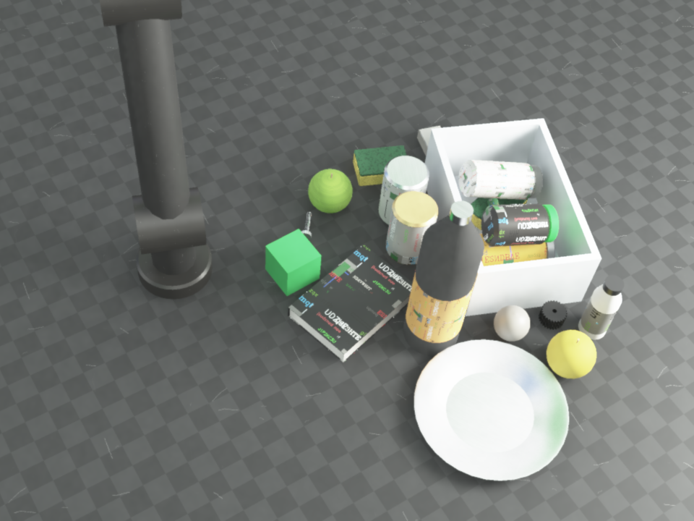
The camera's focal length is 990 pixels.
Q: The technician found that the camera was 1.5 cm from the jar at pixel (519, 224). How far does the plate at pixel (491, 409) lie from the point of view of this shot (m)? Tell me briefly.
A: Approximately 1.5 m.
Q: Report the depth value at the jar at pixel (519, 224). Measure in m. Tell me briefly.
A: About 1.53 m, going by the photo. Is 1.5 cm a typo?
